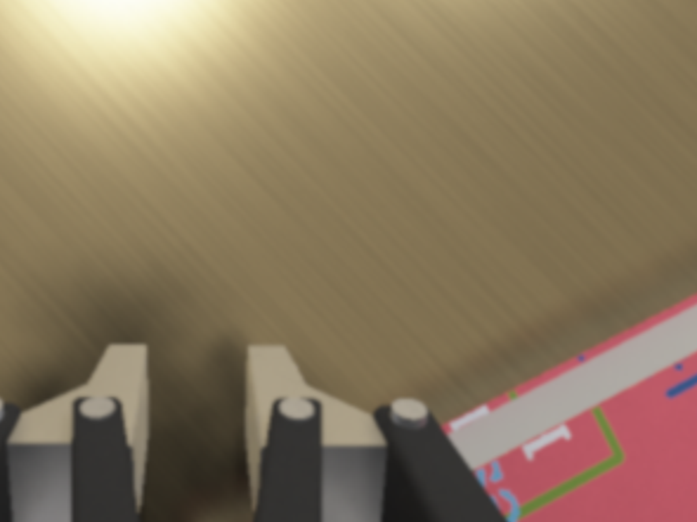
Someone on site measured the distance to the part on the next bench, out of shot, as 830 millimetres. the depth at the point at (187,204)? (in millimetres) 145
